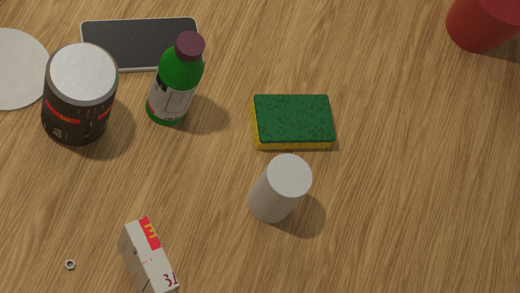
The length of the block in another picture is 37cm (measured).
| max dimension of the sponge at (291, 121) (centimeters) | 10 |
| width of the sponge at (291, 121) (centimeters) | 7 |
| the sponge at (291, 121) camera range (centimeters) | 103 |
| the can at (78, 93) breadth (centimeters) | 7 |
